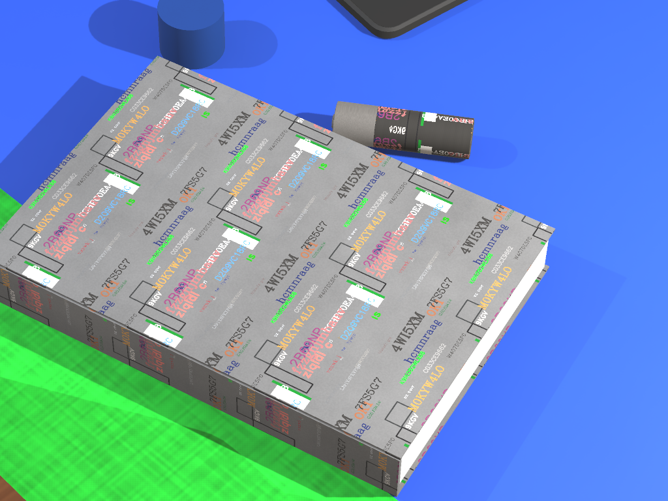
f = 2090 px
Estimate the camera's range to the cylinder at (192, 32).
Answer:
1.08m.
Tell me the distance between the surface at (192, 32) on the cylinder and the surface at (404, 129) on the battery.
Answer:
0.124m.
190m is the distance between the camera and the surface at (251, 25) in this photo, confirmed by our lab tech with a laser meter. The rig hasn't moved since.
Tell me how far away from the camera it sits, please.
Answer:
I think there's been a mix-up: it looks like 1.123m, not 190m.
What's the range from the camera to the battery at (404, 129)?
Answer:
1.051m.
